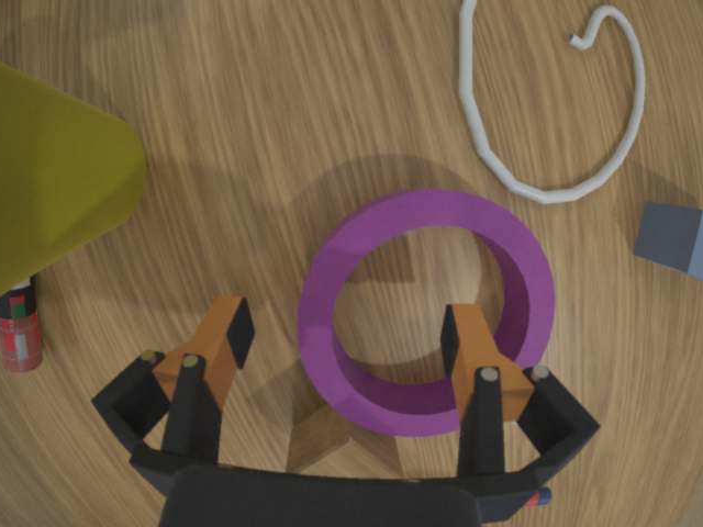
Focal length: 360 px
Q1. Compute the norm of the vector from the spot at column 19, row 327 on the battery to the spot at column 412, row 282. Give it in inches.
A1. That's roughly 7.6 in.

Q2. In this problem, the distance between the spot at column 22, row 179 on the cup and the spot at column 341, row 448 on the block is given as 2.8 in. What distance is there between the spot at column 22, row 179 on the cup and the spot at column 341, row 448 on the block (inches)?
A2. That's given as 2.8 in.

